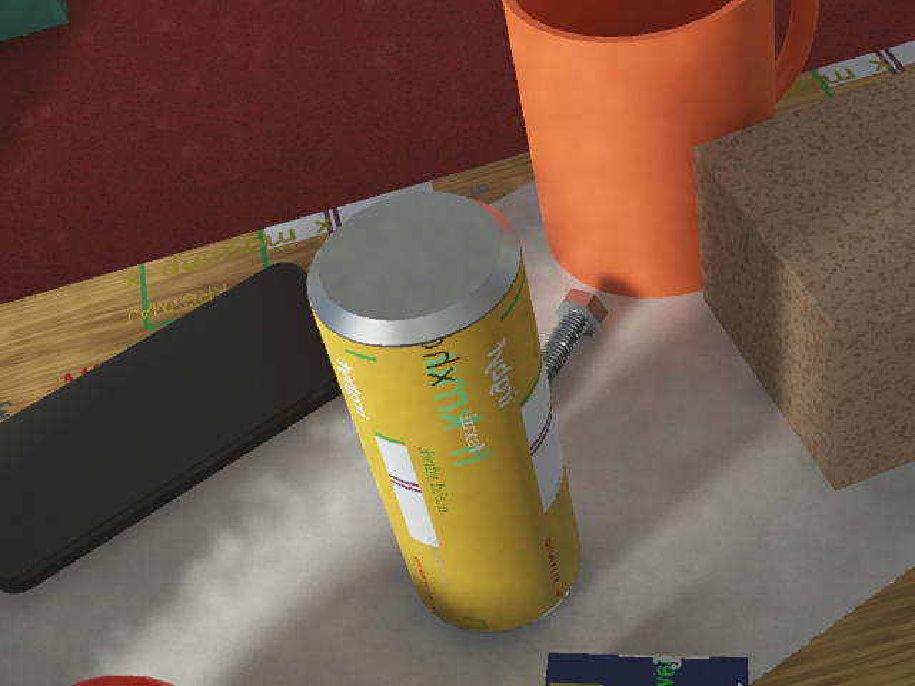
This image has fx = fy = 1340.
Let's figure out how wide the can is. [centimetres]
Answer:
5.1 centimetres
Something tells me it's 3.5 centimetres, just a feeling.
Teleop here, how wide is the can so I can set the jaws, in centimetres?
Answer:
5.1 centimetres
